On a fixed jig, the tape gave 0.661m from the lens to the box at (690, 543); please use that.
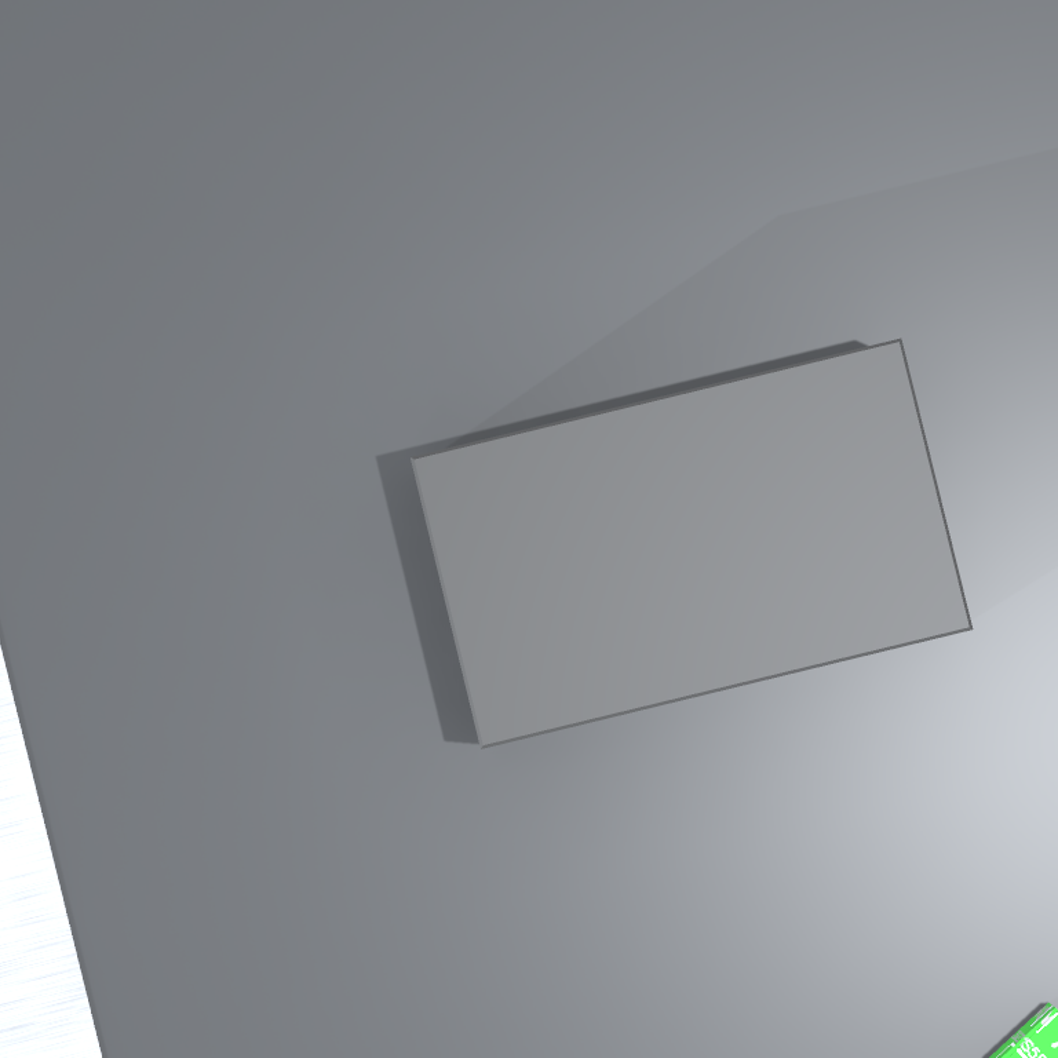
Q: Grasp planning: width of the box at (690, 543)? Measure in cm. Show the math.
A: Distance from the camera = 66.1 cm (from the question)
Edges: (656, 398), (726, 689)
Size in the image = √((726 - 656)² + (689 - 398)²) = 299 px
Focal length ≈ 3700 px
Real size = distance from the camera × size in the image / focal length = 66.1 × 299 / 3700 = 5.3 cm
